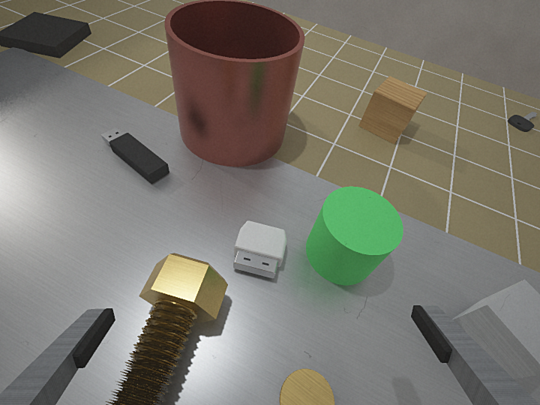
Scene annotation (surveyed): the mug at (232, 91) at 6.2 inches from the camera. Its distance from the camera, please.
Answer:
6.2 inches
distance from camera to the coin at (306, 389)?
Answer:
5 inches
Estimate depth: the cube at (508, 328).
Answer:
5 inches
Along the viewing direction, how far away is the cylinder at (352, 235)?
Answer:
5.4 inches
